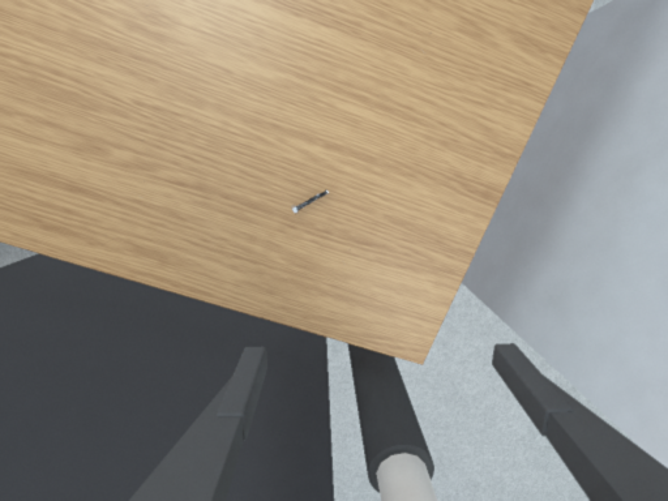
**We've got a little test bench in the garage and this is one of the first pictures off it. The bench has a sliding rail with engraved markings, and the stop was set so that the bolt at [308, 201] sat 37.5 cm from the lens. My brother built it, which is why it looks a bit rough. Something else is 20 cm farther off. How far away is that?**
Going by the figure you gave, it's 57.5 cm.

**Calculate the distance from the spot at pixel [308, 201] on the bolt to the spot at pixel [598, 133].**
In the real scene, the spot at pixel [308, 201] on the bolt and the spot at pixel [598, 133] are separated by 66.9 cm, point to point.

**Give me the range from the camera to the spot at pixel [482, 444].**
The z-distance from the camera to the spot at pixel [482, 444] is 160.4 cm.

